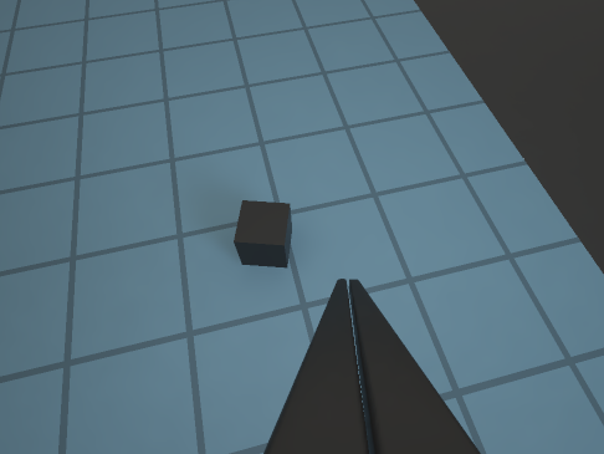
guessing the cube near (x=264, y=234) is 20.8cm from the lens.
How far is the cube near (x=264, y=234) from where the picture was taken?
Approx. 17.6cm.

